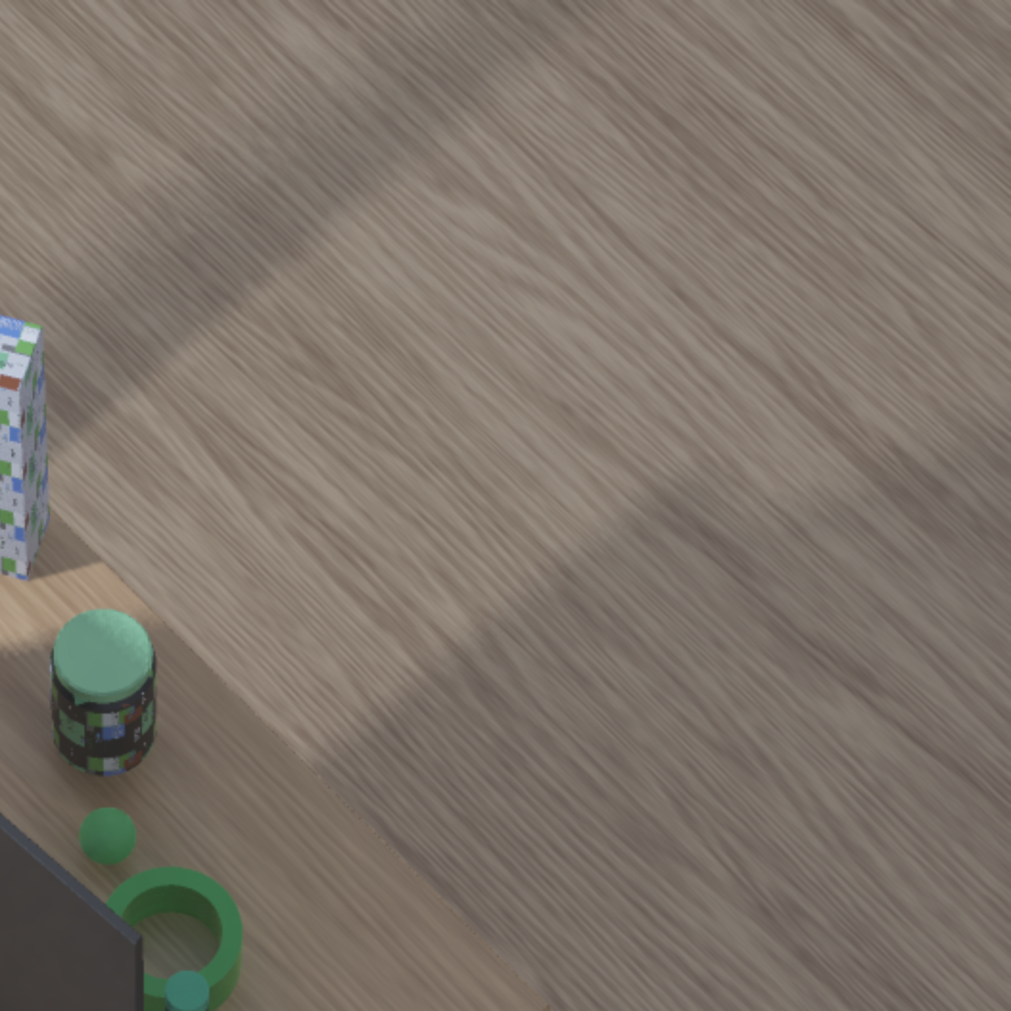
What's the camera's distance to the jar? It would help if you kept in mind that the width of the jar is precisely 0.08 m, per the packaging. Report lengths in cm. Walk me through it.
Actual size: about 8.0 cm (given)
Endpoints: (50, 691), (156, 691)
Apparent size = 156 - 50 = 106 px
Focal length: about 5330 px
Depth = focal length * actual size / apparent size = 5330 * 8.0 / 106 = 402.3 cm
